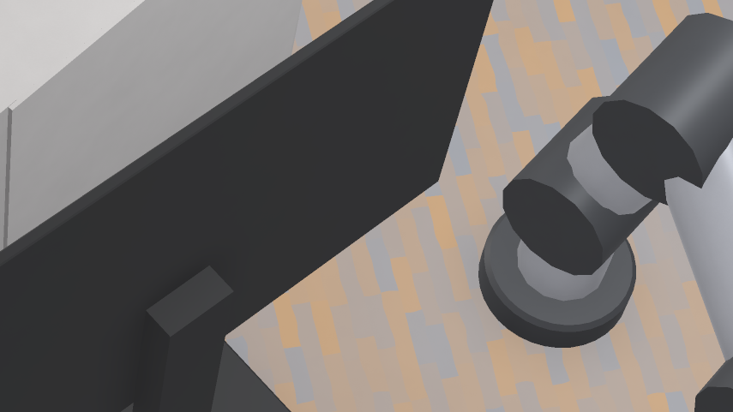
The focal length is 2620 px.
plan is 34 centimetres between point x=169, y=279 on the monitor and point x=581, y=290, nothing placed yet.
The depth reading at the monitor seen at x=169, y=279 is 172 centimetres.
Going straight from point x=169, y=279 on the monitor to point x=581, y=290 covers 44 centimetres.
